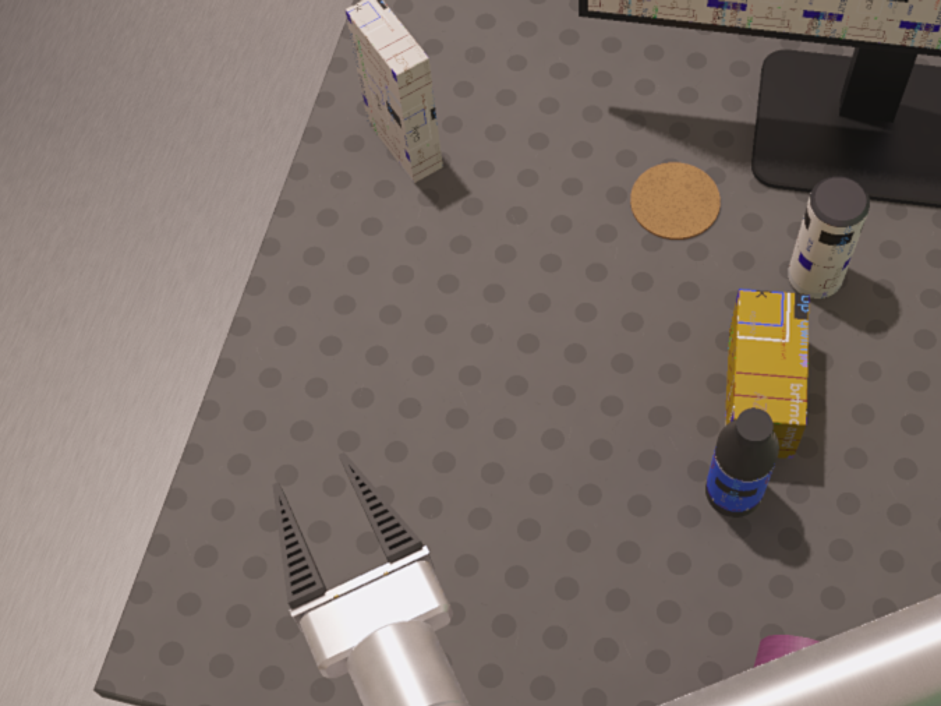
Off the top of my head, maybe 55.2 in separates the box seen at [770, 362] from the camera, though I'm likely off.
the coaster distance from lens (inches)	54.1
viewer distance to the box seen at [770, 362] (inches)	48
